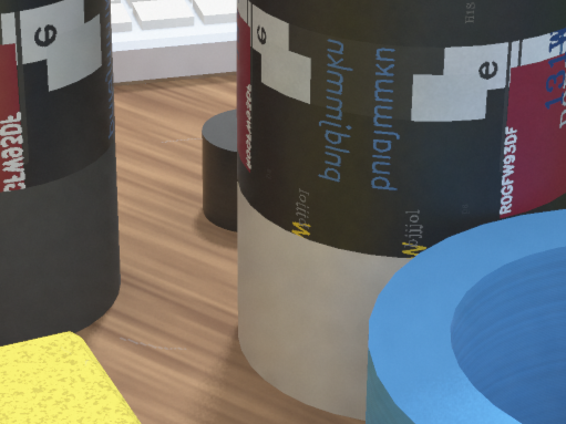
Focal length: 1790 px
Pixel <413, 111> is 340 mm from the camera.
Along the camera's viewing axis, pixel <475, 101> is 340 mm out.
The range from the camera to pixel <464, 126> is 342 mm.
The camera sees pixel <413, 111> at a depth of 340 mm.
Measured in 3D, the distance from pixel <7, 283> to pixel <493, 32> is 124 mm.
